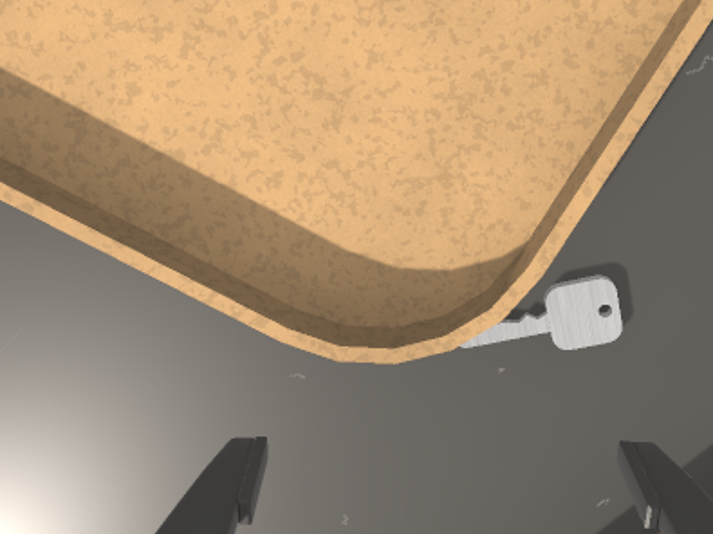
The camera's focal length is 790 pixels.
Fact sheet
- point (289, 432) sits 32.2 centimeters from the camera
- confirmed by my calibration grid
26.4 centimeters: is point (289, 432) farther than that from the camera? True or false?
true
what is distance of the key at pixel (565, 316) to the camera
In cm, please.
29 centimeters
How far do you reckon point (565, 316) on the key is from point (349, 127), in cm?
10.6 centimeters
